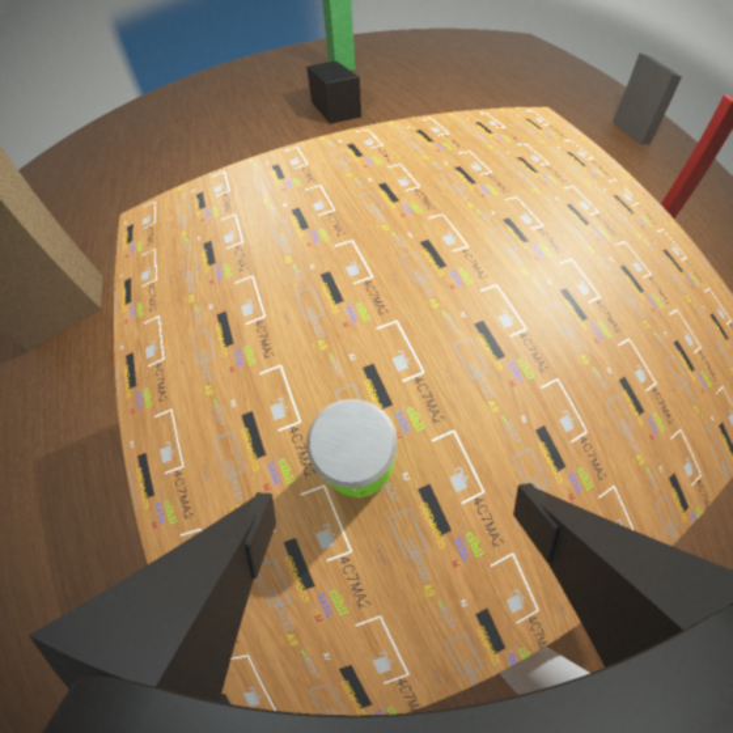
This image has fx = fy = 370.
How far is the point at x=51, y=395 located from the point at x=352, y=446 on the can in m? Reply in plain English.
They're about 1.76 m apart.
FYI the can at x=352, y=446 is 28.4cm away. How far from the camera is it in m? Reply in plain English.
0.284 m, going by the figure you gave.
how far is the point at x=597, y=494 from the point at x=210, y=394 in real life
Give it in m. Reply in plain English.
I get 0.485 m.
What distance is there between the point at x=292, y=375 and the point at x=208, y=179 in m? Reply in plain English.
Straight line: 0.475 m.
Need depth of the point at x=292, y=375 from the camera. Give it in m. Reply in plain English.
0.432 m.
